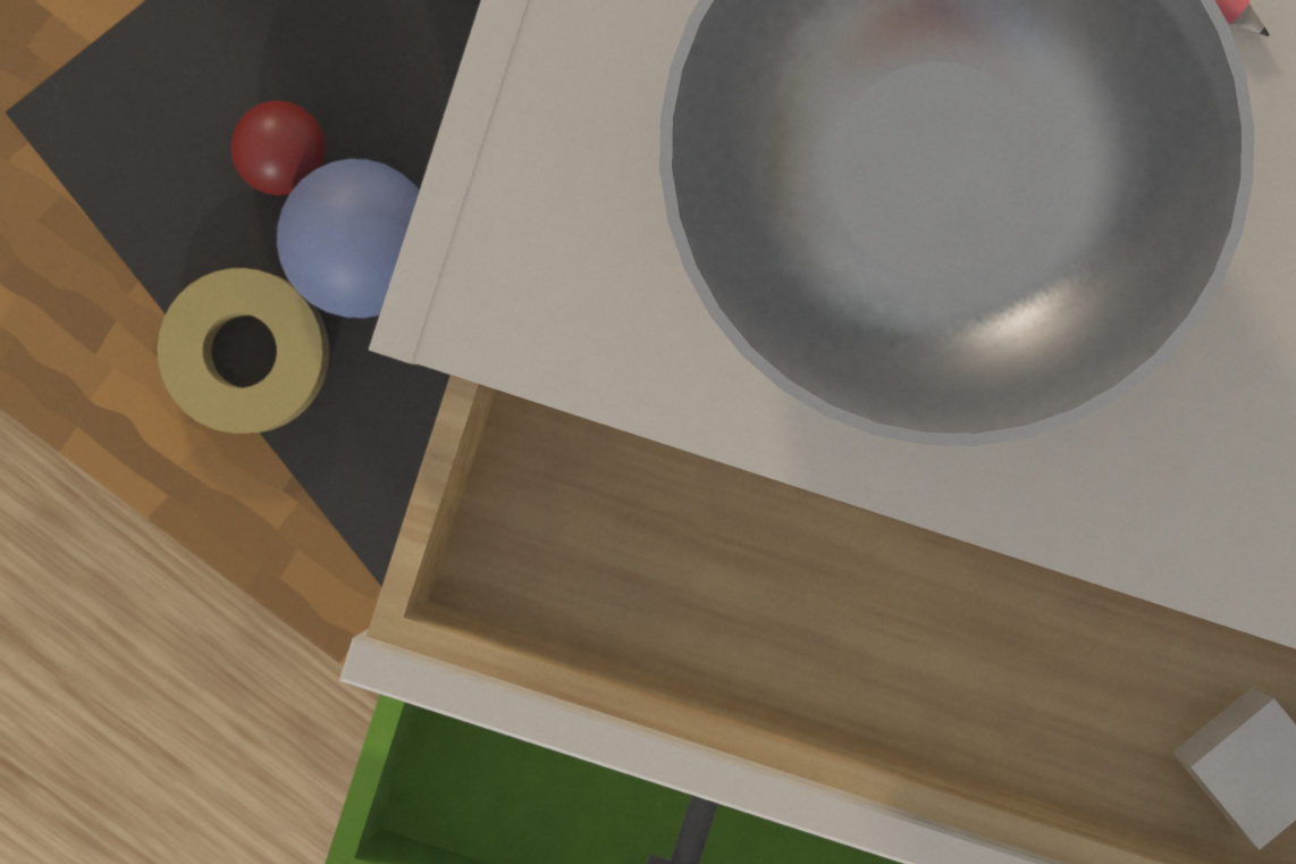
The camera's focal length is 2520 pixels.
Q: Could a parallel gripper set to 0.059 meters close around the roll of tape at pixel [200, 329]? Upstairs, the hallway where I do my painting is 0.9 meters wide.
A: no
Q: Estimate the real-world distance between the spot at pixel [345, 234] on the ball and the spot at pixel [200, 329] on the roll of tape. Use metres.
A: about 0.092 meters
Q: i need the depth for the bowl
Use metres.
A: about 0.653 meters
